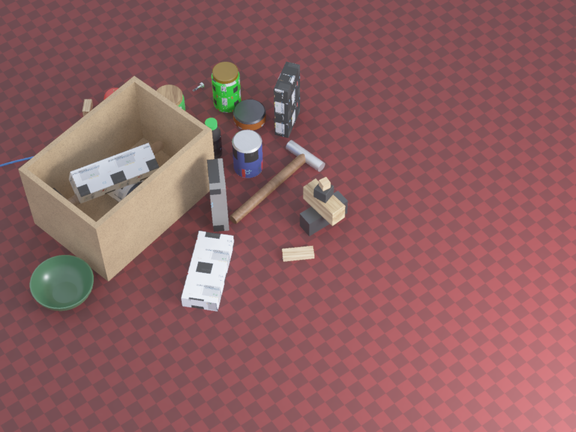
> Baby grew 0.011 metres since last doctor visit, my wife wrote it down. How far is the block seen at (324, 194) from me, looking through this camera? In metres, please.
3
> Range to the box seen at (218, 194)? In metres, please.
2.9
